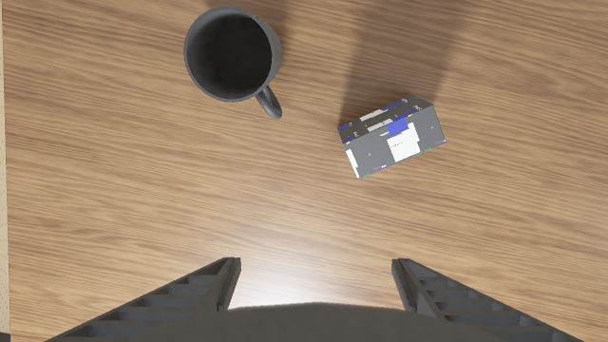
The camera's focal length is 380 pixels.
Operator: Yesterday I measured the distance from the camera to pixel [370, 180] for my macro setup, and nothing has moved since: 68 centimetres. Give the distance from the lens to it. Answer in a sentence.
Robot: I'll go with the given 68 centimetres.
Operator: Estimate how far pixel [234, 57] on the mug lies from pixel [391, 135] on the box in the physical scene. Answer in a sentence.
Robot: It comes to 28.2 centimetres.
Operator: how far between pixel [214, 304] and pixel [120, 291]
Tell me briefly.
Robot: Straight line: 75.7 centimetres.
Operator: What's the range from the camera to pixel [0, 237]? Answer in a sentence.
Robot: That's 184.9 centimetres.
